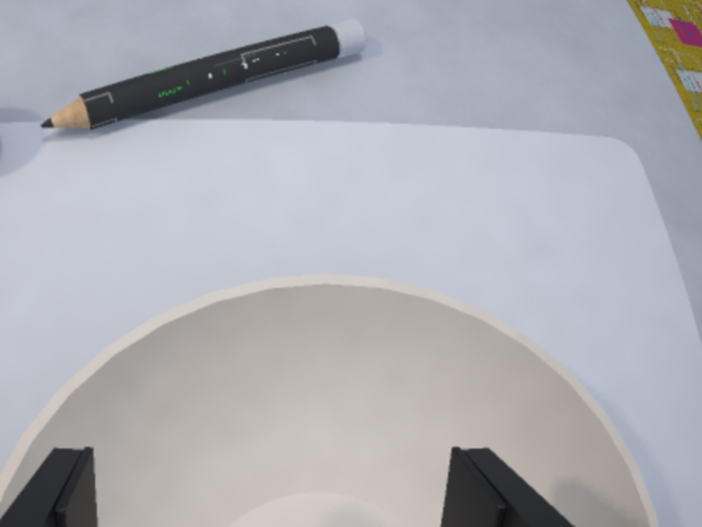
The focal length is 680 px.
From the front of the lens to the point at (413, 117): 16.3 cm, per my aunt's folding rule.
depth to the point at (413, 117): 16.3 cm
